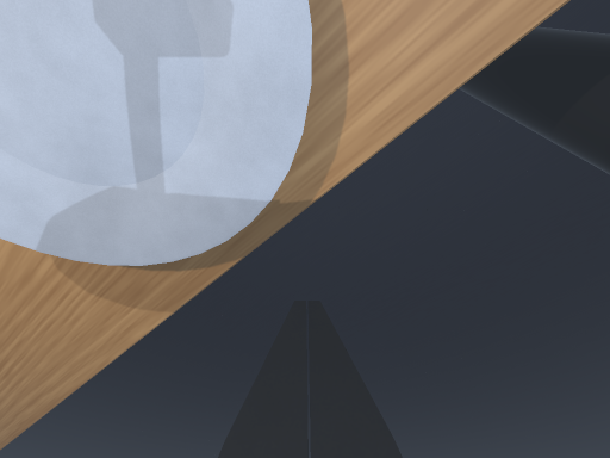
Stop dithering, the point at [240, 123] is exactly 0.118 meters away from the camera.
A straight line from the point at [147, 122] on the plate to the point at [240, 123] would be 0.039 meters long.
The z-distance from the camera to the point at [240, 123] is 0.118 meters.
